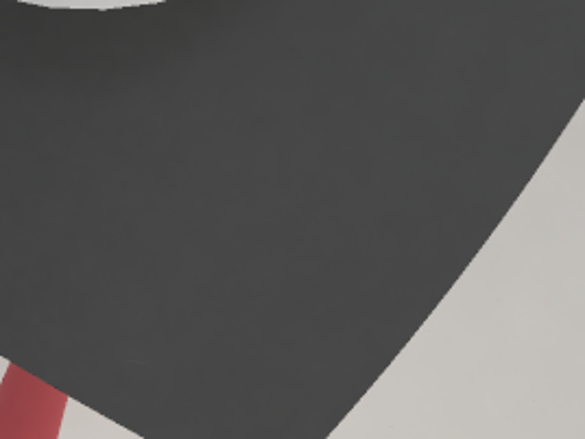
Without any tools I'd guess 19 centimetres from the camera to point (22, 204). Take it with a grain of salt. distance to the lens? Roughly 22.3 centimetres.
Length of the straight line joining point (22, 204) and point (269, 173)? Roughly 8.2 centimetres.
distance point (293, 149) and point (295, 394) Roughly 9.1 centimetres.
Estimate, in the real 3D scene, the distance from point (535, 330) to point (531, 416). Roughly 17 centimetres.
